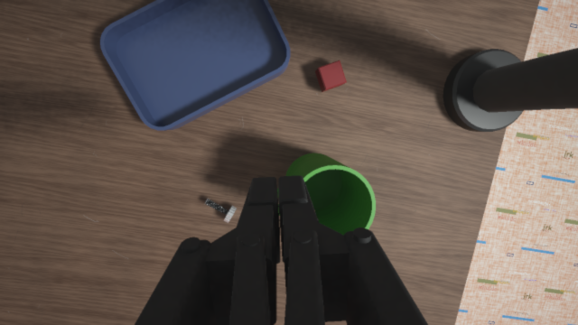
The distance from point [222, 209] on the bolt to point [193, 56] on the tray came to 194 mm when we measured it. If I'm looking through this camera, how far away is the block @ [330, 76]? 340 mm
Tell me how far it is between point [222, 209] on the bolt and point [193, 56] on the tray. 194 mm
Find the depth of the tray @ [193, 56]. 351 mm
